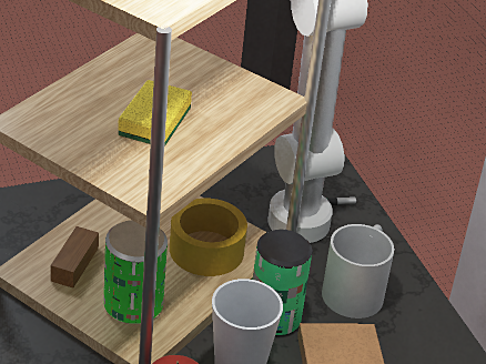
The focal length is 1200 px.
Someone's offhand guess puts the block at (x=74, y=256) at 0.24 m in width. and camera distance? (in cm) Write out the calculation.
Physical span ≈ 3.8 cm
Edges: (62, 248), (87, 264)
Span in the image = √((87 - 62)² + (264 - 248)²) = 30 px
Depth = focal length × physical span / span in the image = 1200 × 3.8 / 30 = 152.0 cm
